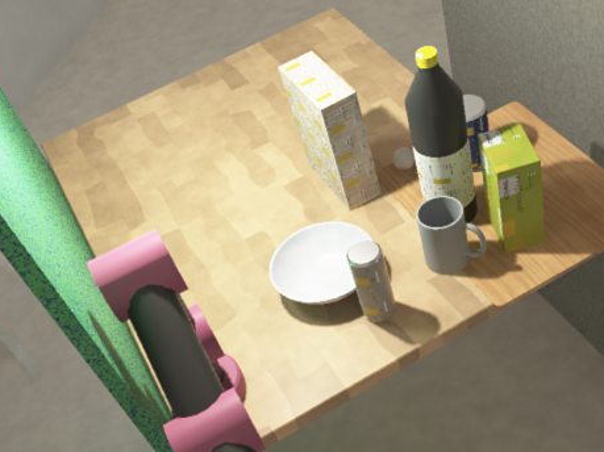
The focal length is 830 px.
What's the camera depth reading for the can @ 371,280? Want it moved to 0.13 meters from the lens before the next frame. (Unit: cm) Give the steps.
Real size ~ 5.0 cm
Endpoints: (356, 286), (389, 276)
Size in pixels = sqrt((389 - 356)**2 + (286 - 276)**2) = 34 px
Distance from the camera = focal length * real size / size in pixels = 830 * 5.0 / 34 = 122.1 cm
